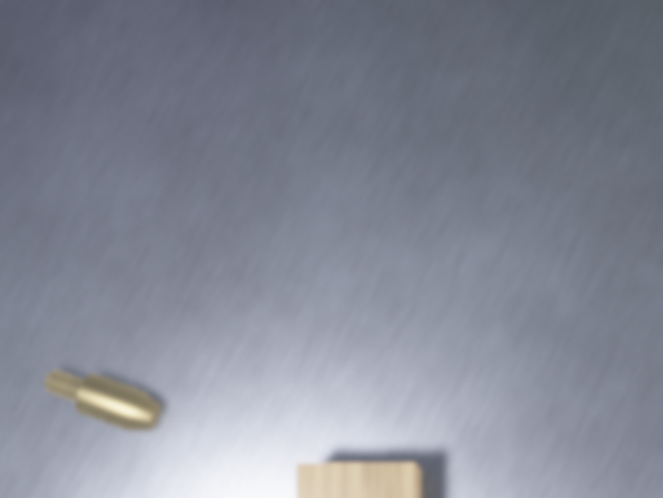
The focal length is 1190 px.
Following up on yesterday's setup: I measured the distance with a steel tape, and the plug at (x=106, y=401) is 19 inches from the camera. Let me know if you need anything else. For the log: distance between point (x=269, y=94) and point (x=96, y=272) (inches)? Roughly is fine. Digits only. 4
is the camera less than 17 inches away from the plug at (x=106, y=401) no
